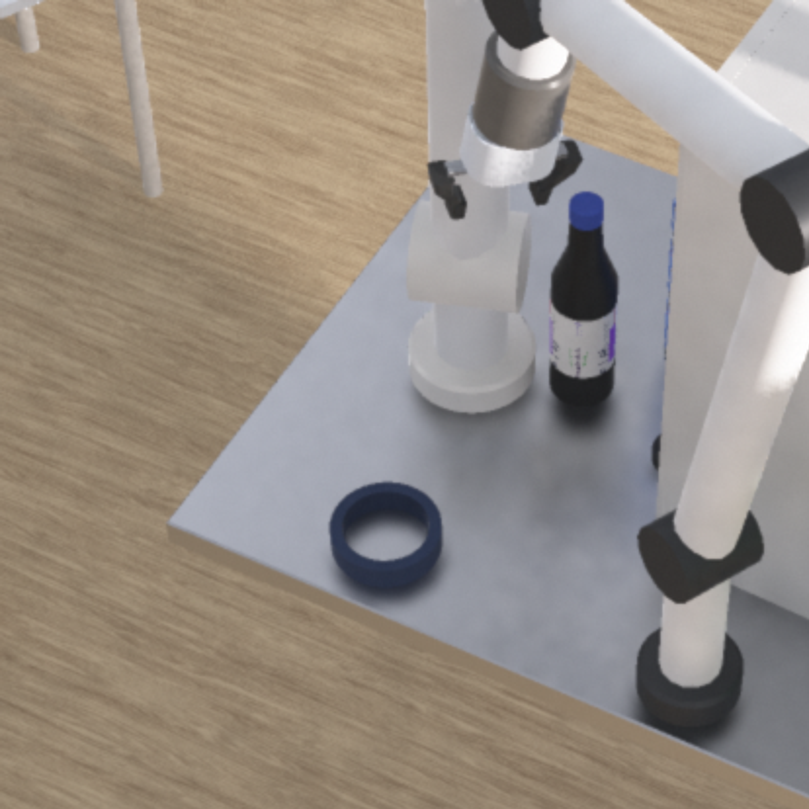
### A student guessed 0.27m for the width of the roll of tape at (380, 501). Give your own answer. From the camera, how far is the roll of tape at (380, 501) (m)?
Looks like 2.31m.

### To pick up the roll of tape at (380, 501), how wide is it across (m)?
My estimate is 0.09m.

